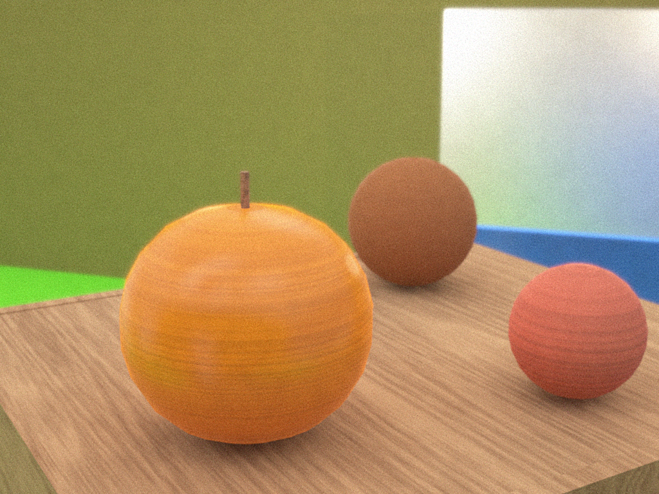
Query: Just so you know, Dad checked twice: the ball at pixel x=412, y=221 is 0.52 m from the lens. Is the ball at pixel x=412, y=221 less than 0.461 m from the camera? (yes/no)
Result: no
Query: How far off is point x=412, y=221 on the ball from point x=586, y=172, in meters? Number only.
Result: 3.407
